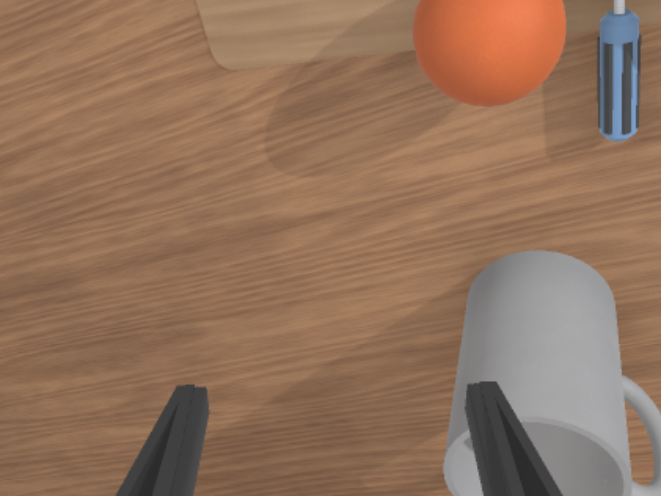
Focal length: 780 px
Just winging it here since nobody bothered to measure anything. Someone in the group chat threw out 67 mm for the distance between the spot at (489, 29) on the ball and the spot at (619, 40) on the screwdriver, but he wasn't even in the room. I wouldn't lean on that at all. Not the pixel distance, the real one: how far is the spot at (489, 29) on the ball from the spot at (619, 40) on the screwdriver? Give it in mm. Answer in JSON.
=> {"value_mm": 65}
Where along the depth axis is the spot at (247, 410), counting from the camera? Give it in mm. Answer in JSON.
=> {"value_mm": 505}
